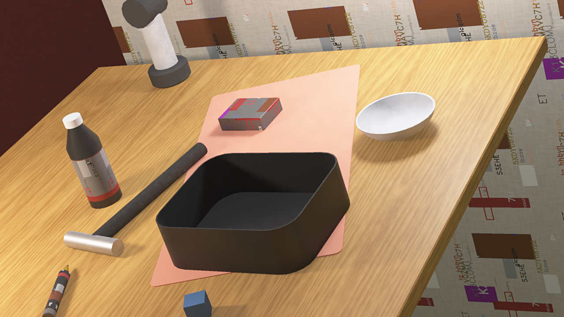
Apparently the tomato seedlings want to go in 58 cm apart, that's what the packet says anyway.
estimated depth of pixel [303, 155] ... 171 cm
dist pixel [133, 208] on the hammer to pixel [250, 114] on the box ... 29 cm
